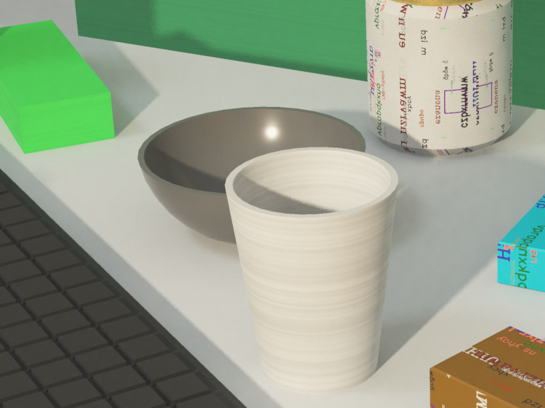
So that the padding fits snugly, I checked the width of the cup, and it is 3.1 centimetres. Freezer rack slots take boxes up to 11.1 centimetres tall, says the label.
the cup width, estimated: 3.1 centimetres
